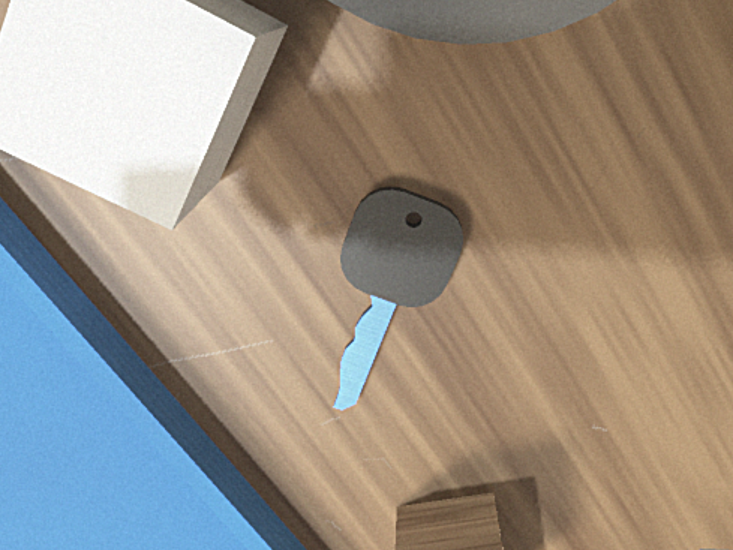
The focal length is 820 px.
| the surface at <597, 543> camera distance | 0.231 m |
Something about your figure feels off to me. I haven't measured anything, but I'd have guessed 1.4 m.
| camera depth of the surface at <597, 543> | 0.231 m |
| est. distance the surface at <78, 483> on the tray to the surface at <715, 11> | 0.202 m |
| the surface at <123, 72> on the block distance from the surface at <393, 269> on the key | 0.079 m |
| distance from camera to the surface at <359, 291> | 0.209 m |
